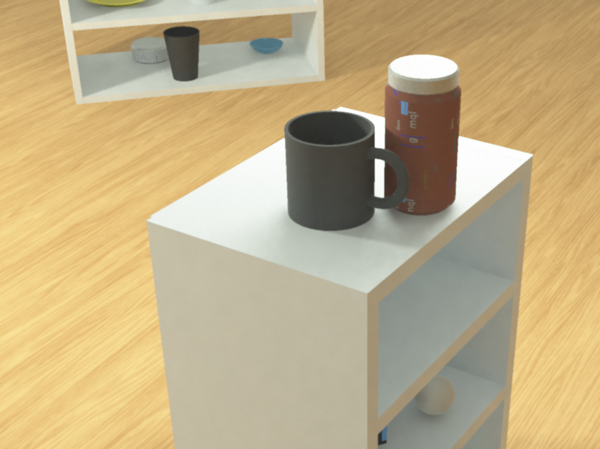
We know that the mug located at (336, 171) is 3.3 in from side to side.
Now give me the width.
I'll go with the given 3.3 in.

